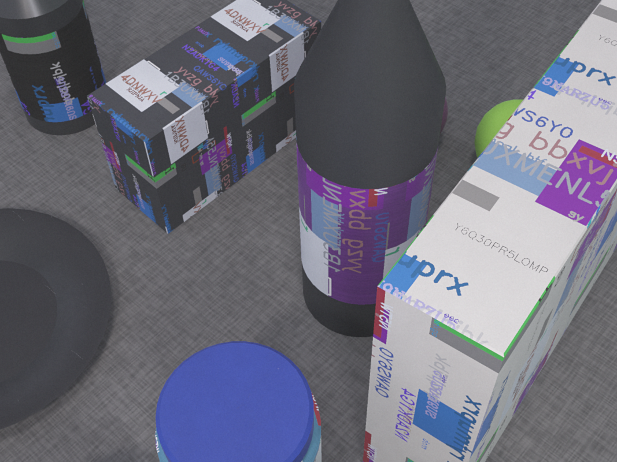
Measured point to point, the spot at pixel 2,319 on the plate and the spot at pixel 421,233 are 0.326m apart.
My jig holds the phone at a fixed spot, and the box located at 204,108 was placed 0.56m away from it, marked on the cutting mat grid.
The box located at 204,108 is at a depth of 0.56m.
